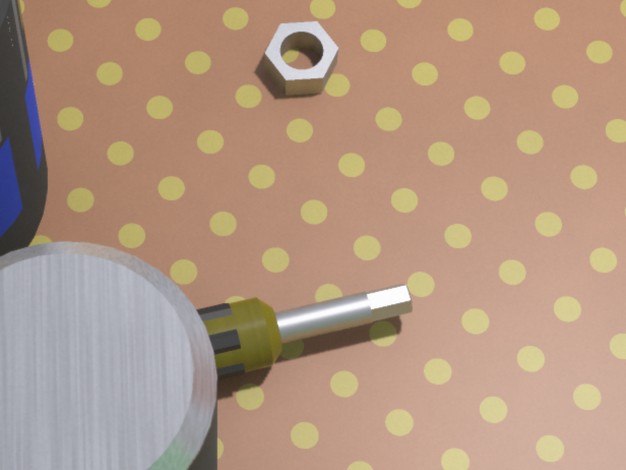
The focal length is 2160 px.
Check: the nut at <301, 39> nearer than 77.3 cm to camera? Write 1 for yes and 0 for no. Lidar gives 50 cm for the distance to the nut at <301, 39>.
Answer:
1
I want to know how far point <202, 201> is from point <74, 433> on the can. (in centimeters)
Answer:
It comes to 15.7 cm.
